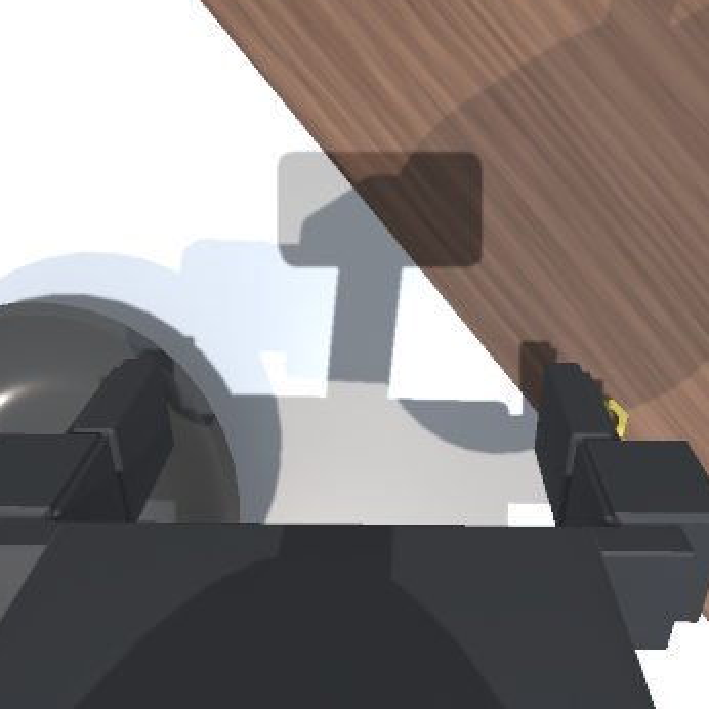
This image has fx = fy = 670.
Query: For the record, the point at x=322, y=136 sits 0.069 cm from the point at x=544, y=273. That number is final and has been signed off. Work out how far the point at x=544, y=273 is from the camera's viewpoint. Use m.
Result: Depth: 0.172 meters.
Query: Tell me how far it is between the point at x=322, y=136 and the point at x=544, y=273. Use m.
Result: About 0.069 meters, going by the photo. Is 0.069 cm a typo?
